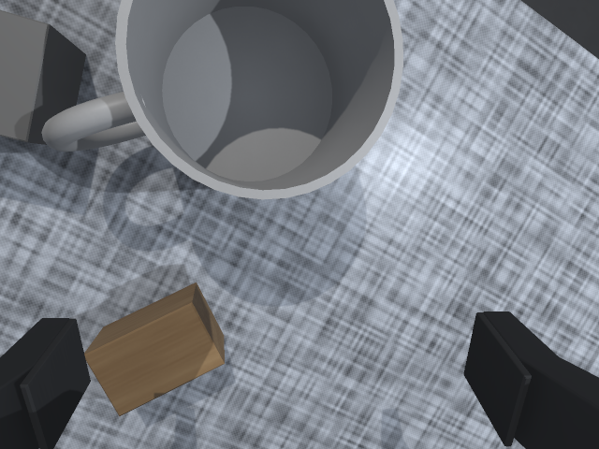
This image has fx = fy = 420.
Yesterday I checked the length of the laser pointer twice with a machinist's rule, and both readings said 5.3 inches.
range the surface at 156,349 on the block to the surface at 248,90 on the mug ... 5 inches
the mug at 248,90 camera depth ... 8 inches
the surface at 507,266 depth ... 9.7 inches
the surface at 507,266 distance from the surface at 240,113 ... 6.8 inches
